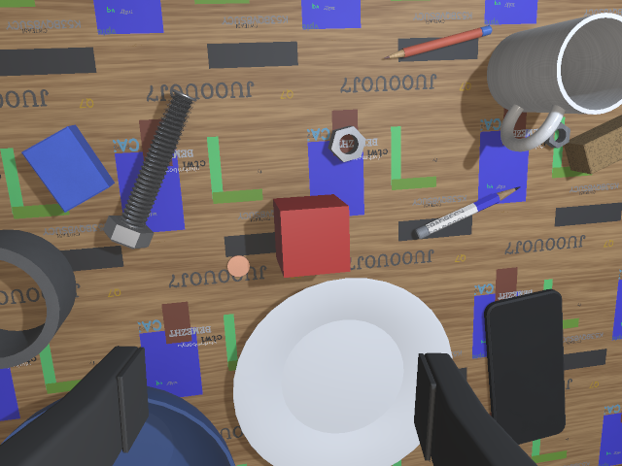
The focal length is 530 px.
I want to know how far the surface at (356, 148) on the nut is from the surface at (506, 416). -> 31.1cm
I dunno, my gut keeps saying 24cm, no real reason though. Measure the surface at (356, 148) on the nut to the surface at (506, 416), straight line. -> 31.1cm
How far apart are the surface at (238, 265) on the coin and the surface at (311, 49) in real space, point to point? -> 18.5cm
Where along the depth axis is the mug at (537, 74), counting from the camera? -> 37.4cm
